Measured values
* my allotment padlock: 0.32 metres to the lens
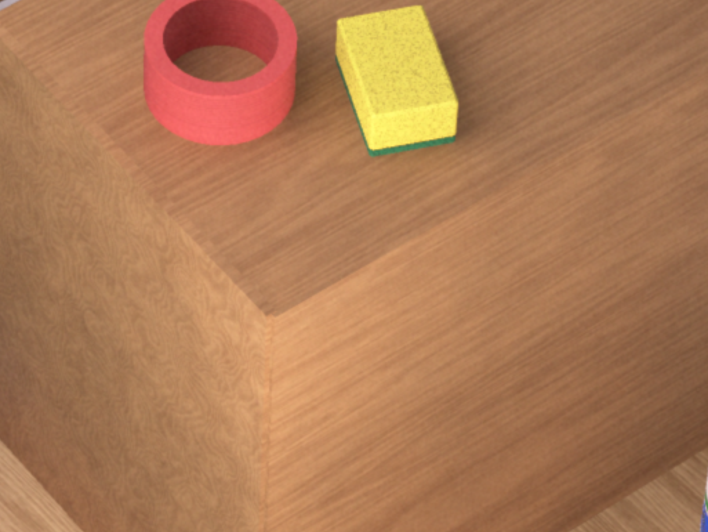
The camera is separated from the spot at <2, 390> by 3.64 metres.
